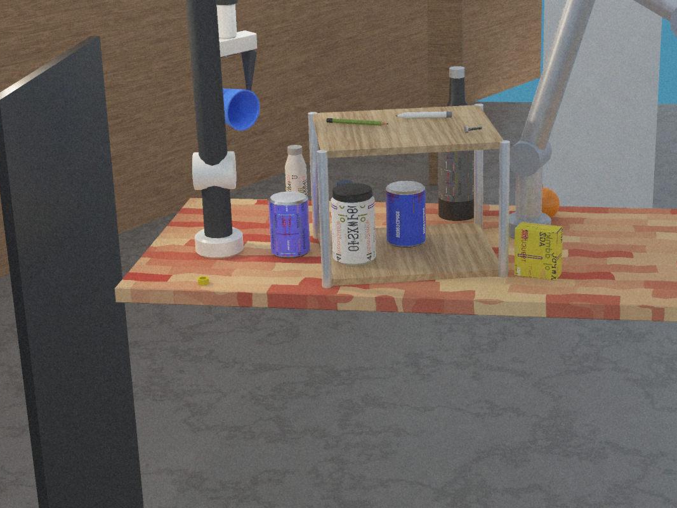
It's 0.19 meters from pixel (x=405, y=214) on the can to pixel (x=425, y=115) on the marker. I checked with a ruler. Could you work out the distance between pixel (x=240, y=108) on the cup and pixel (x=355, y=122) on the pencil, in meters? About 0.57 meters.
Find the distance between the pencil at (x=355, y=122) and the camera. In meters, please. About 2.58 meters.
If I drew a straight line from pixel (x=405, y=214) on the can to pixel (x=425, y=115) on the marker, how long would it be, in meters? 0.19 meters.
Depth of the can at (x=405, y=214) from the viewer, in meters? About 2.62 meters.
